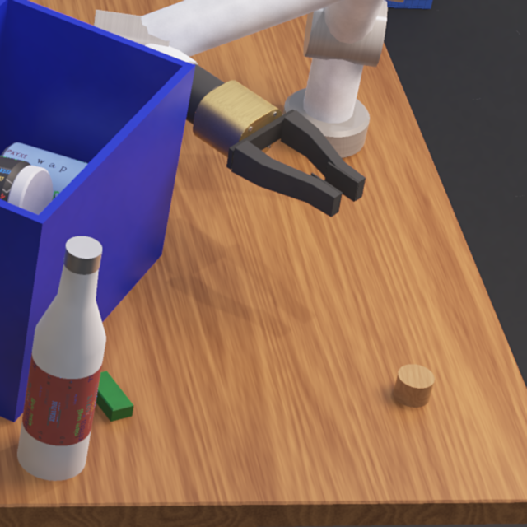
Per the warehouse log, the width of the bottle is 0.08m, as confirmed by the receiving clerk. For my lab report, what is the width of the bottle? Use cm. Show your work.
Physical size ≈ 8.0 cm (given)
So the width is 8.0 cm.
